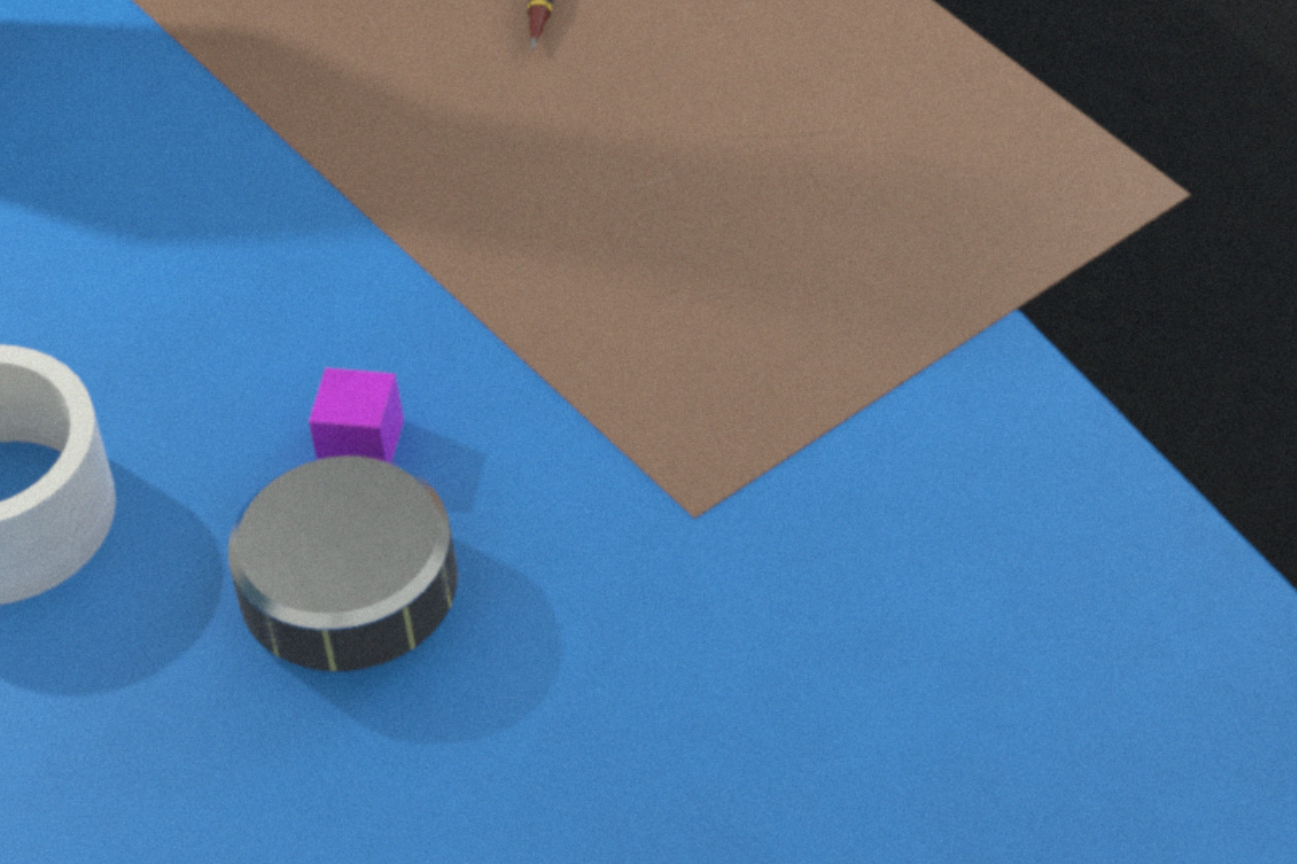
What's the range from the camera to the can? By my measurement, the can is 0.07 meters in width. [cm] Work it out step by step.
True size ≈ 7.0 cm, as given
Edge pixels: (235, 591), (451, 537)
Size in the image = sqrt((451 - 235)^2 + (591 - 537)^2) = 223 px
Focal length ≈ 4000 px
Distance from the camera = focal length * true size / size in the image = 4000 * 7.0 / 223 = 125.6 cm
